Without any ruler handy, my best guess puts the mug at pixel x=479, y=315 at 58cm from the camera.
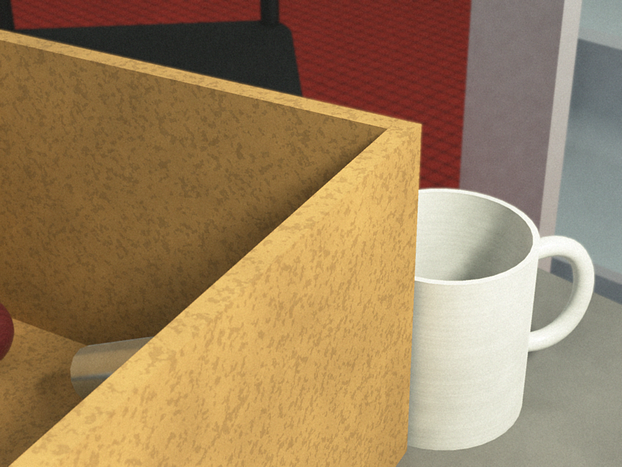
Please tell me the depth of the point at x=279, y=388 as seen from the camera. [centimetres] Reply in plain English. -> 39.1cm or so.
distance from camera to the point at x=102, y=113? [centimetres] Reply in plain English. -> The point at x=102, y=113 sits about 51.8cm away.
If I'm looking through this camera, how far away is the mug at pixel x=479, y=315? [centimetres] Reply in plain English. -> Depth: 49.8cm.
